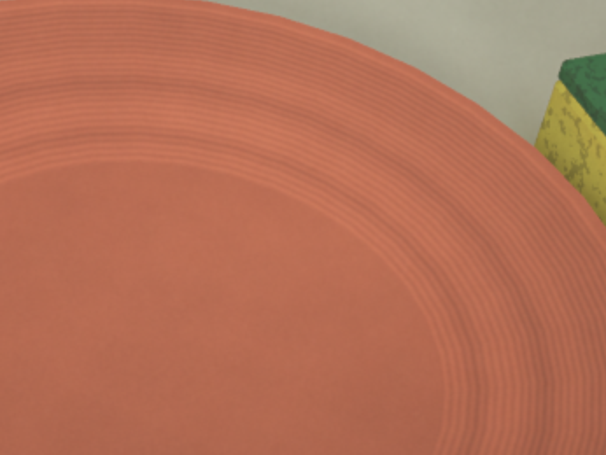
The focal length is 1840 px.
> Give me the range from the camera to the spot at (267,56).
The depth at the spot at (267,56) is 516mm.
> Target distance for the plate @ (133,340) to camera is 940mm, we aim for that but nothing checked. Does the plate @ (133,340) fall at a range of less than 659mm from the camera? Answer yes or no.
yes
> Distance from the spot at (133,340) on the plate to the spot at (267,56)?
A string stretched from the spot at (133,340) on the plate to the spot at (267,56) would measure 106mm.
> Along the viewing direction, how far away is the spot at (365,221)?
Seen from the camera, the spot at (365,221) lies at a depth of 491mm.
